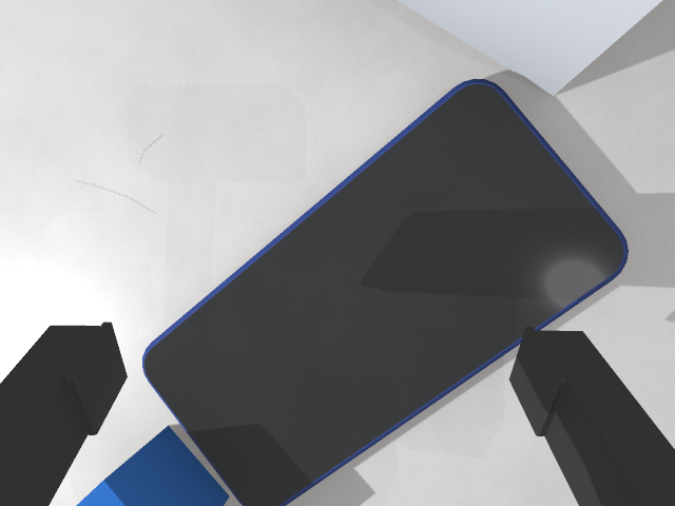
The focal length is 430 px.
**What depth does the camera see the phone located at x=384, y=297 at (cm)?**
13.8 cm.

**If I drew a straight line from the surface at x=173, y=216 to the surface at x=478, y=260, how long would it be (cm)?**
10.6 cm.

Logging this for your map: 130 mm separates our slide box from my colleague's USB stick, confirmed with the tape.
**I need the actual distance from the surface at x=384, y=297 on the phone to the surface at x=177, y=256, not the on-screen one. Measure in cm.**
7.7 cm.

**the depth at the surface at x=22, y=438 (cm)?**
7.5 cm.

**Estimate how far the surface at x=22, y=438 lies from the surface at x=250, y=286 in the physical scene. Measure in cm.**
7.7 cm.

